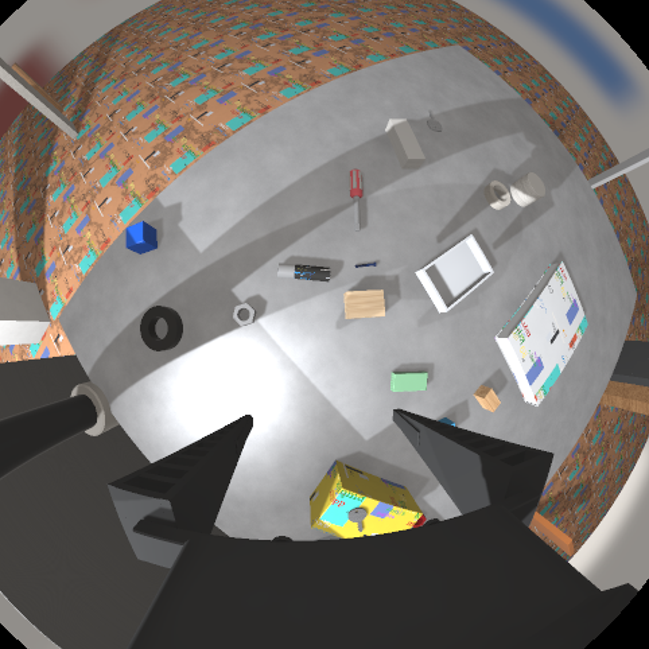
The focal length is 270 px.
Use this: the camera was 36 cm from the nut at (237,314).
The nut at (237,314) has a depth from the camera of 36 cm.
